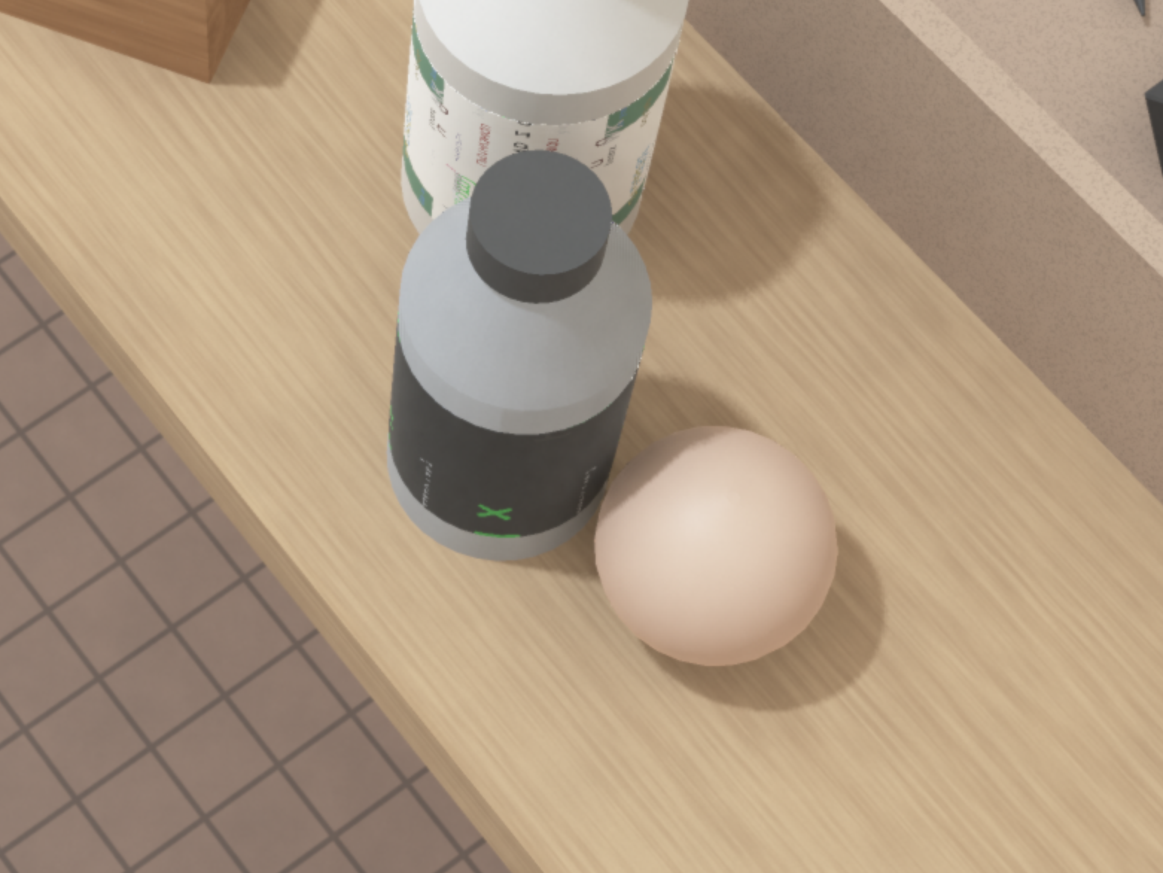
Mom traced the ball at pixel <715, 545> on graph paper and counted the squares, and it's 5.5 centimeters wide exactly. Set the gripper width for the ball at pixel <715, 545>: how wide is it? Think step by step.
True span ≈ 5.5 cm (your figure)
So the width is 5.5 cm.
